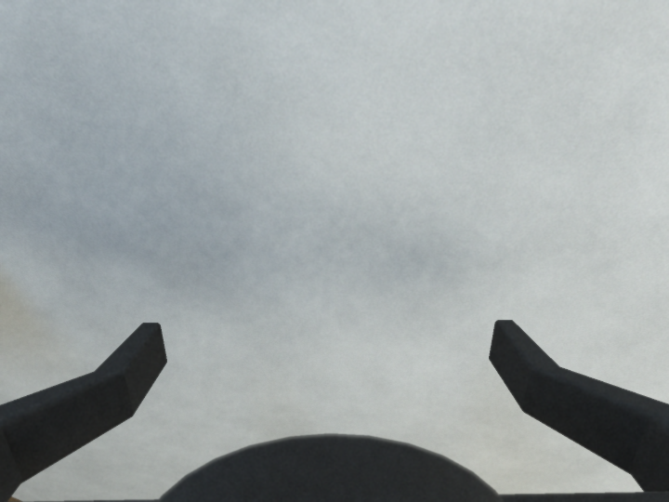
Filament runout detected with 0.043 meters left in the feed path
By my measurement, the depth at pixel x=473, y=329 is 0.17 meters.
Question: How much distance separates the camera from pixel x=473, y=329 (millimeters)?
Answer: 170 millimetres

